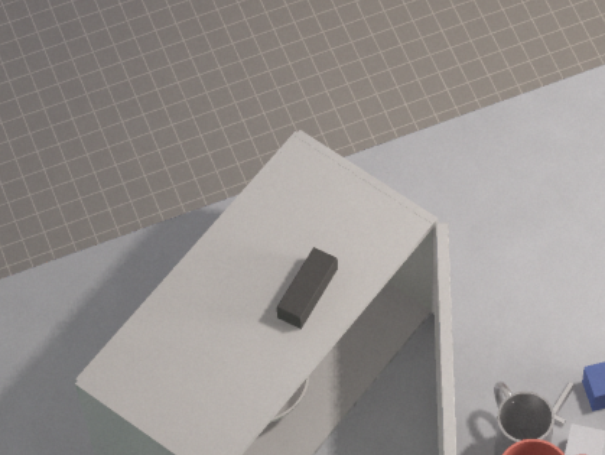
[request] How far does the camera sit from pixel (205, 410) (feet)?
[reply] 8.8 feet.
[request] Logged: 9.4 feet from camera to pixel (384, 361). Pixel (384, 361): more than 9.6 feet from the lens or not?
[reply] No.
